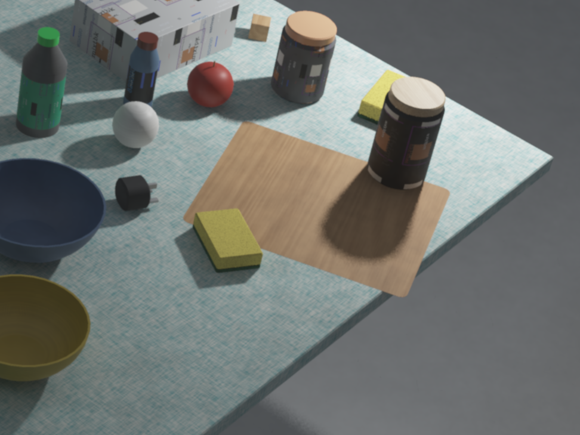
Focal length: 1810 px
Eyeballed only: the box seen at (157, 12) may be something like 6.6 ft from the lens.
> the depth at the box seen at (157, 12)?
9 ft
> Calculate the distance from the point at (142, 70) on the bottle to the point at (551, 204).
4.6 ft
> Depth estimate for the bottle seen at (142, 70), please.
8.6 ft
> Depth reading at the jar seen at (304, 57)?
8.9 ft
